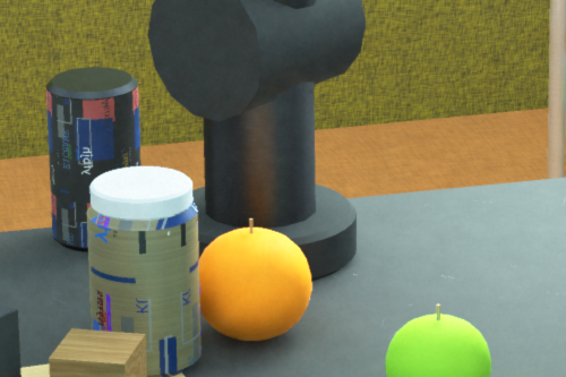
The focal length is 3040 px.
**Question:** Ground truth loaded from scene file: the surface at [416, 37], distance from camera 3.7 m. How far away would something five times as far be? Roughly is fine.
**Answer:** It works out to 18.5 m.

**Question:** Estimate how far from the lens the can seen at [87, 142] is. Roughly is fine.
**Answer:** Along the camera's viewing axis, the can seen at [87, 142] is 1.7 m out.

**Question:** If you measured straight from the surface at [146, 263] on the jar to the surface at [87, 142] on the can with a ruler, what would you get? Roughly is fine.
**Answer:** Taking depth into account, the surface at [146, 263] on the jar and the surface at [87, 142] on the can are 0.2 m apart.

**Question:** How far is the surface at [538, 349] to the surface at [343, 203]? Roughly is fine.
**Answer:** As the crow flies, the surface at [538, 349] to the surface at [343, 203] is 0.2 m.

